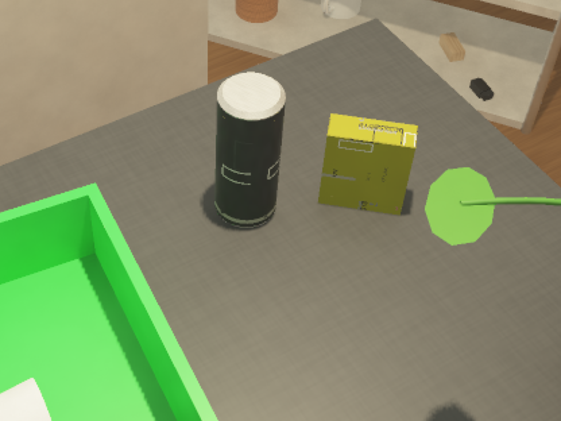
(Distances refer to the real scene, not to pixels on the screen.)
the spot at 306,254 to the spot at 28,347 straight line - 24.1 cm
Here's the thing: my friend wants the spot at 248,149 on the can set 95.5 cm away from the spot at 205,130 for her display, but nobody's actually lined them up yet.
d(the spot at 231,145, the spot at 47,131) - 68.3 cm
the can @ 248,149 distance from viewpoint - 79.8 cm
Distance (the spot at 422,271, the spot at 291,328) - 12.6 cm
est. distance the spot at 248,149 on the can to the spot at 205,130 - 16 cm
